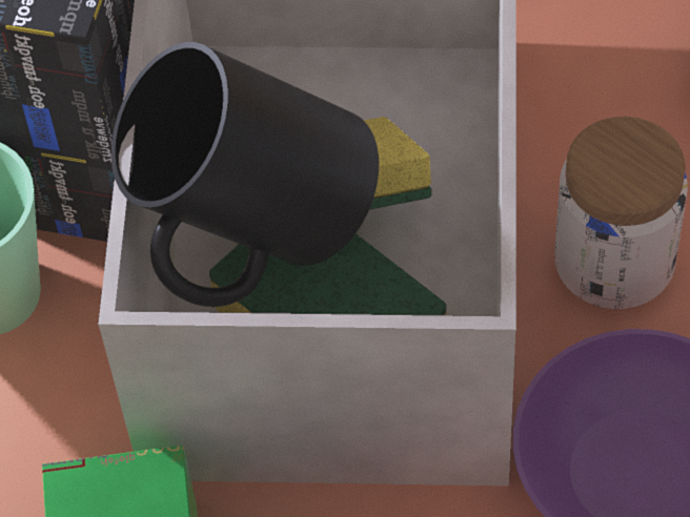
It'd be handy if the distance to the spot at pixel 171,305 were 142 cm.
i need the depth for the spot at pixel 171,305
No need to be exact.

Around 128 cm.

